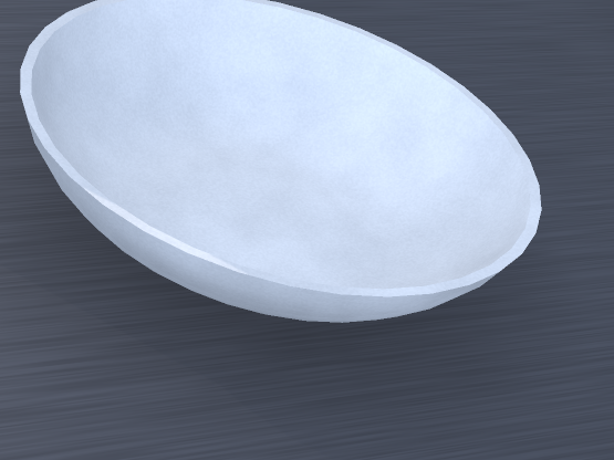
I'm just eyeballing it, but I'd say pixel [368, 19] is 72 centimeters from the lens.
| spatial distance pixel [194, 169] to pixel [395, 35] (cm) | 13.7 |
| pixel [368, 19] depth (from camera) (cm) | 63.2 |
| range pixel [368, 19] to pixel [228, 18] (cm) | 10.1 |
